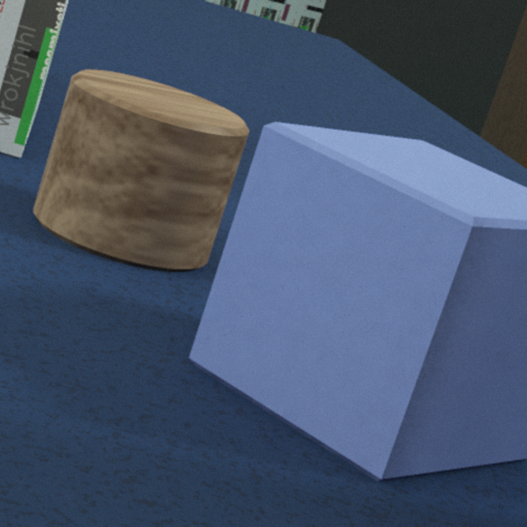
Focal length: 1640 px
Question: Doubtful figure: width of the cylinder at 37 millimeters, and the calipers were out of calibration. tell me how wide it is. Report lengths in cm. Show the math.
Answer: Distance from the camera: about 37.3 cm
Opposite edges: (51, 146), (226, 199)
Span in pixels = sqrt((226 - 51)^2 + (199 - 146)^2) = 183 px
Actual span = distance from the camera * span in pixels / focal length = 37.3 * 183 / 1640 = 4.2 cm
